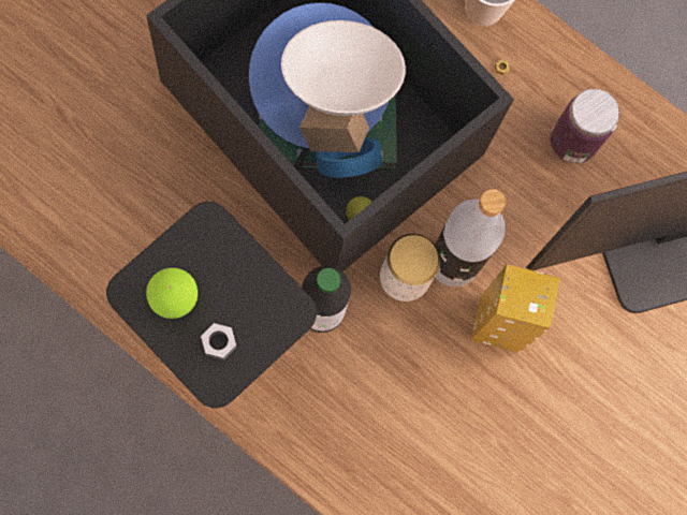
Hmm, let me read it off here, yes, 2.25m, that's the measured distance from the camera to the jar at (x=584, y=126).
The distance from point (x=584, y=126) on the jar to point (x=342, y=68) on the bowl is 0.48m.
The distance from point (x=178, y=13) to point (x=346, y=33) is 0.32m.
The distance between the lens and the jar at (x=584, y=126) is 2.25m.
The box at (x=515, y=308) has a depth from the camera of 2.06m.
